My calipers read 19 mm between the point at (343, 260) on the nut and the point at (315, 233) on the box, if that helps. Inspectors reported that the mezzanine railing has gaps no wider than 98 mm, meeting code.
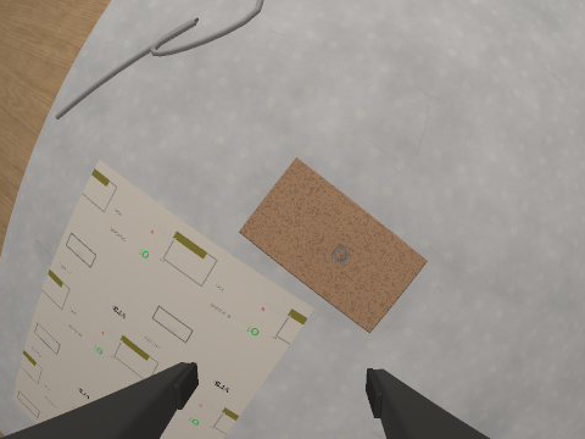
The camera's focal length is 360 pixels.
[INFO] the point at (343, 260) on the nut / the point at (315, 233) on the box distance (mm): 19
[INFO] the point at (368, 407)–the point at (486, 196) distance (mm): 142
